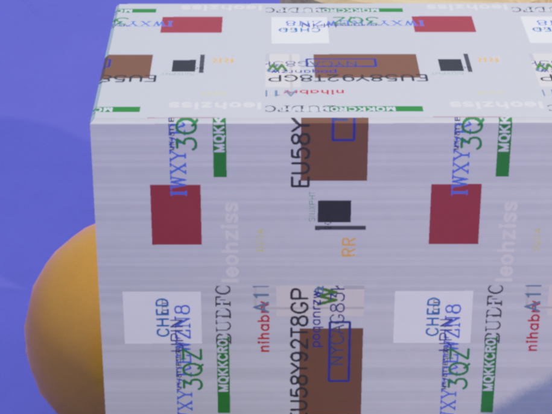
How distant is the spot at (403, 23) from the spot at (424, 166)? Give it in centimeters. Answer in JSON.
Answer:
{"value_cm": 5}
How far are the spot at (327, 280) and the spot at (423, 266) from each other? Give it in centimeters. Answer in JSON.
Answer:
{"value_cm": 1.9}
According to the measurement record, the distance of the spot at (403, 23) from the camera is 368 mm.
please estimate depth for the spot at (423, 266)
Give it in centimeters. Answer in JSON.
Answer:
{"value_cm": 33.7}
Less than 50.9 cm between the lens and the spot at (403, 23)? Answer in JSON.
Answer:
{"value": true}
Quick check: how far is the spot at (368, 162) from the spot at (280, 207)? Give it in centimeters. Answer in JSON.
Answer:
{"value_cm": 1.9}
